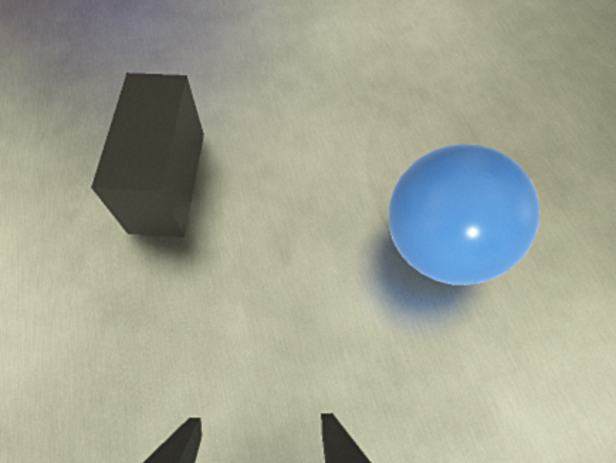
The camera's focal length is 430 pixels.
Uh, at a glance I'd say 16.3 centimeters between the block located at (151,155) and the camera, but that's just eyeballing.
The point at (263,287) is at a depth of 21.3 centimeters.
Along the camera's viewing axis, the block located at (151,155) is 19.1 centimeters out.
